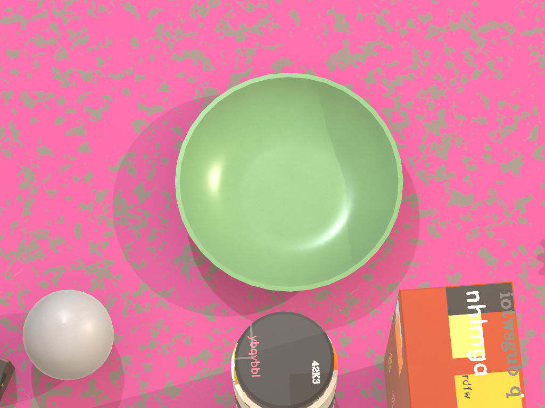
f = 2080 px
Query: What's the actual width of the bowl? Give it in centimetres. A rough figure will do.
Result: Approximately 14 cm
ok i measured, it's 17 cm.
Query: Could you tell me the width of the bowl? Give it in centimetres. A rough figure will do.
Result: 17 cm
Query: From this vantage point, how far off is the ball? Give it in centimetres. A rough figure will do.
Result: Approximately 149 cm
